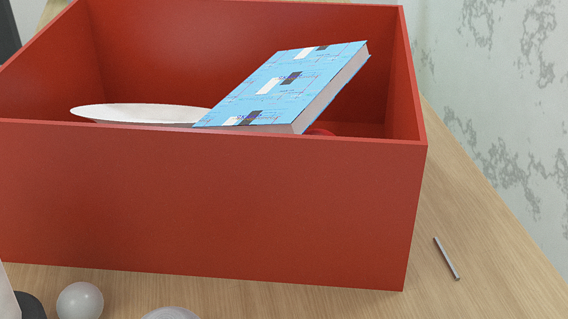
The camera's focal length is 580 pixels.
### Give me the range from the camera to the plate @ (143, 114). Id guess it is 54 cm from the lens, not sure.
~70.6 cm

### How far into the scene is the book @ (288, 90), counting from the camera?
~56.5 cm

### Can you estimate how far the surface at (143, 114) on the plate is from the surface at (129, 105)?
~2.6 cm

